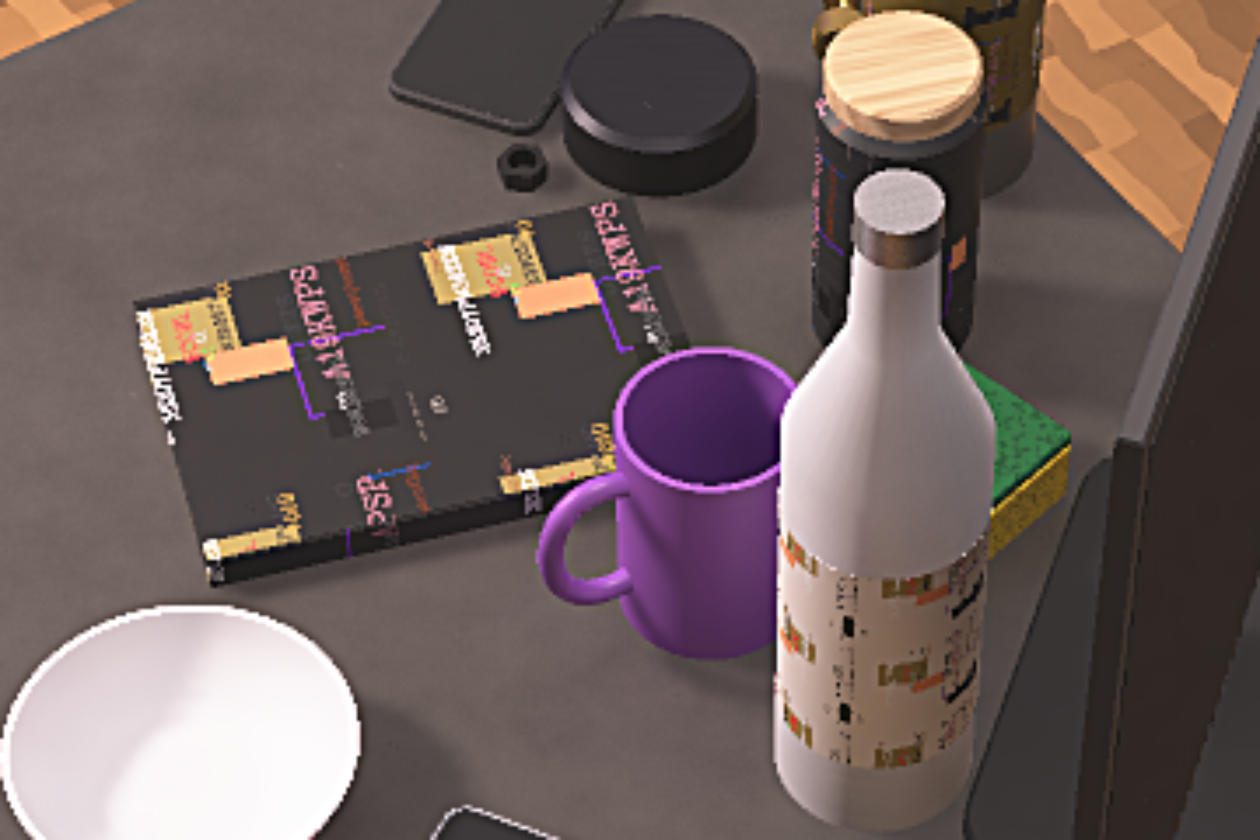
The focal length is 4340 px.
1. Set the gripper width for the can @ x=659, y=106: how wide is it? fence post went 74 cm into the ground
about 8 cm
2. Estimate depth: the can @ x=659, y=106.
about 185 cm
